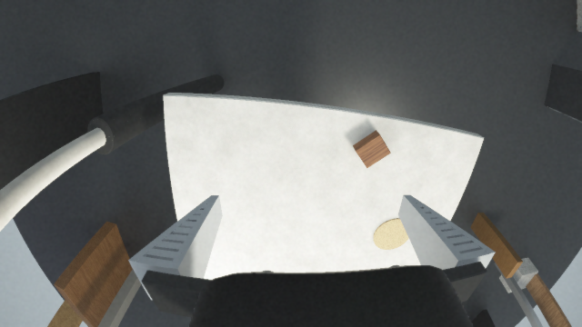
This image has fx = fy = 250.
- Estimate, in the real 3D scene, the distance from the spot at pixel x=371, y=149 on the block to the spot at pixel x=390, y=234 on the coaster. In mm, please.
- Measured in 3D, the distance from the spot at pixel x=371, y=149 on the block to the spot at pixel x=390, y=234 on the coaster is 237 millimeters.
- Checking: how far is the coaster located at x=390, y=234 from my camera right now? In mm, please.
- The z-distance from the camera to the coaster located at x=390, y=234 is 527 millimeters.
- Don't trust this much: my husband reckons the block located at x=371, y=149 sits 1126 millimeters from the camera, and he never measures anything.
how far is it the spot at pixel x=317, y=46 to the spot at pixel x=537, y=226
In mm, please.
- A straight line from the spot at pixel x=317, y=46 to the spot at pixel x=537, y=226 would be 2680 millimeters long.
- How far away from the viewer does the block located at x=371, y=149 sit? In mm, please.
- The depth of the block located at x=371, y=149 is 418 millimeters.
